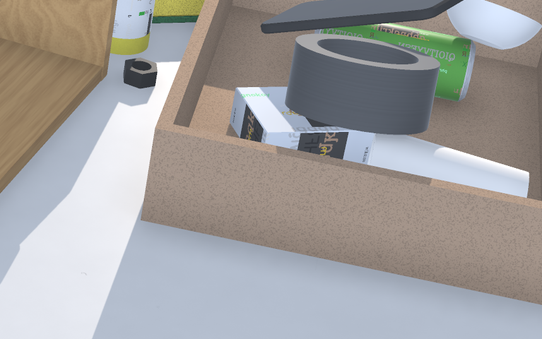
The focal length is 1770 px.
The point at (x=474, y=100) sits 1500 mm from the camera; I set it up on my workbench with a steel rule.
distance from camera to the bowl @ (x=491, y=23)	1428 mm
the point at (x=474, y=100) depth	1500 mm
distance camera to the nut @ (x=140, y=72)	1416 mm
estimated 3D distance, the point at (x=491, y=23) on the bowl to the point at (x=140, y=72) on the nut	286 mm
